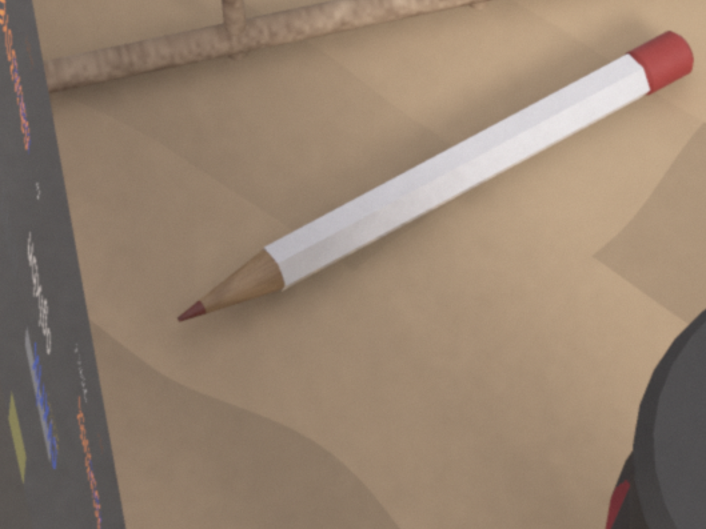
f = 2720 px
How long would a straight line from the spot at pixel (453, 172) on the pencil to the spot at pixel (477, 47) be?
4 cm
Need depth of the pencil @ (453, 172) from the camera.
48.2 cm
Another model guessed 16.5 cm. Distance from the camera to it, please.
48.2 cm
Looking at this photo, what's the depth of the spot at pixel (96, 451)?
31.4 cm
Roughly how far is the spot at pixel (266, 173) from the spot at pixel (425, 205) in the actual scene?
3.2 cm
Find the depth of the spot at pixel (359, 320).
47.2 cm
